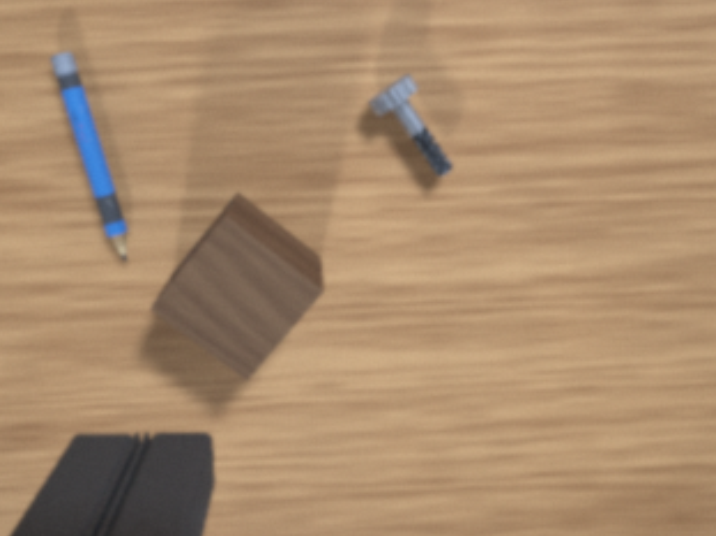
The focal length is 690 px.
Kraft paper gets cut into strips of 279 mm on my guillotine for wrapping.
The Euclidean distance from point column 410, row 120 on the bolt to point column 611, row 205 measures 95 mm.
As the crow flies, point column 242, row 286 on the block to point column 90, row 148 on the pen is 84 mm.
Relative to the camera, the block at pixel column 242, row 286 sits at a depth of 245 mm.
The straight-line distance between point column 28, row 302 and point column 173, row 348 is 64 mm.
